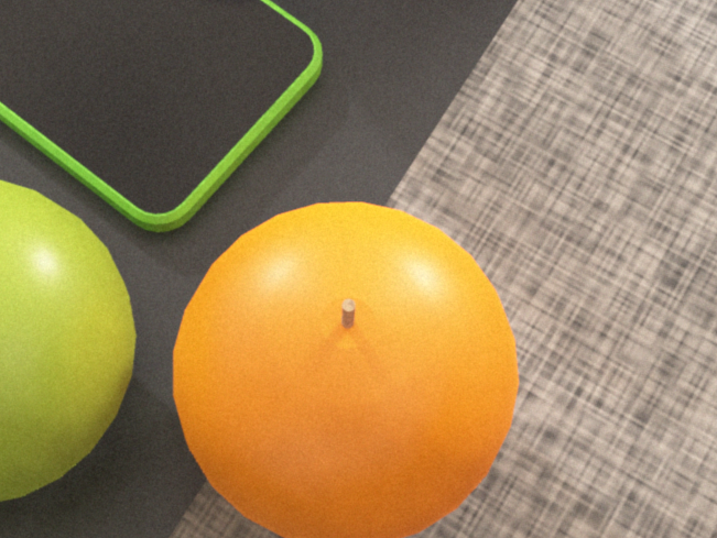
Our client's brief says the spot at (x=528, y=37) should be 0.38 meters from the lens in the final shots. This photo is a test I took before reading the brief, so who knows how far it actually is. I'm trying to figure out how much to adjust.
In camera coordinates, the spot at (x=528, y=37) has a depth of 0.384 meters.
